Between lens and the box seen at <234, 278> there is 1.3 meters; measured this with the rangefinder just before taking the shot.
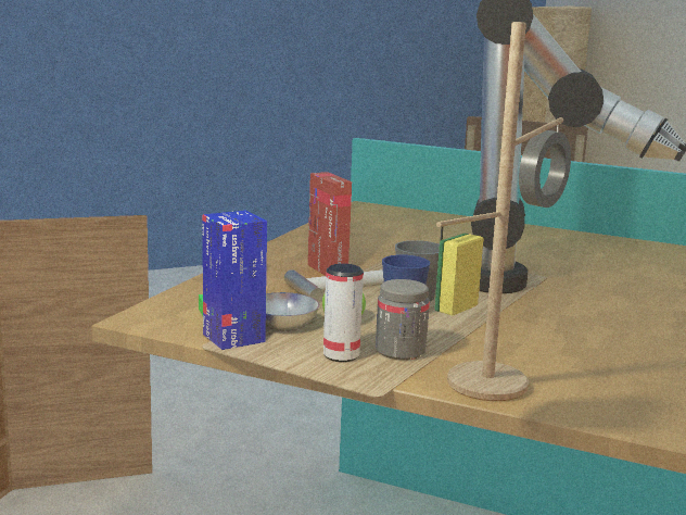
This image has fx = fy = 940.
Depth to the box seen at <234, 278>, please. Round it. It's 1.3 meters away.
